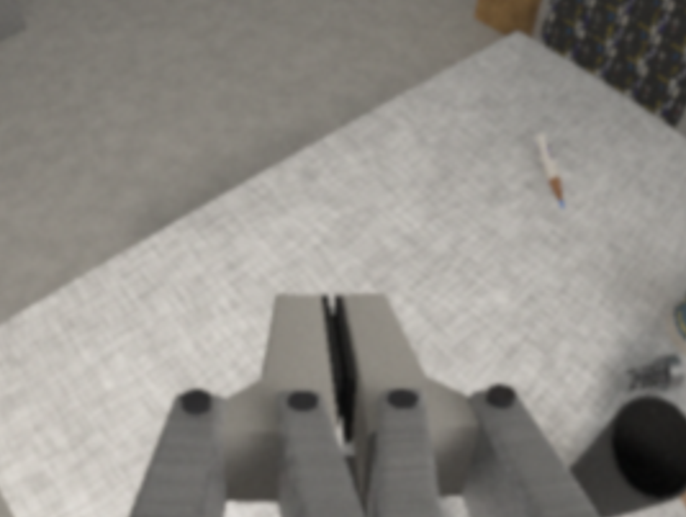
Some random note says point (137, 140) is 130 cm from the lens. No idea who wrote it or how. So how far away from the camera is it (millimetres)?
Relative to the camera, point (137, 140) sits at a depth of 1584 mm.
